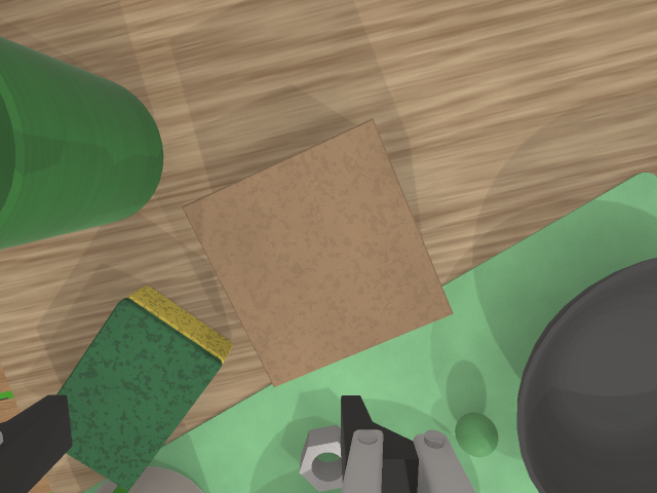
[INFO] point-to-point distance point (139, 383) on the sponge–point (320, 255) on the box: 0.13 meters.
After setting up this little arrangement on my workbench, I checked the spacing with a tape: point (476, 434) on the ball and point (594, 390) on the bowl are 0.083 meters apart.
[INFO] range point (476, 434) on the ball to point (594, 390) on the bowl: 0.083 meters.
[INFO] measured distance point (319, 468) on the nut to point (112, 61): 0.275 meters.
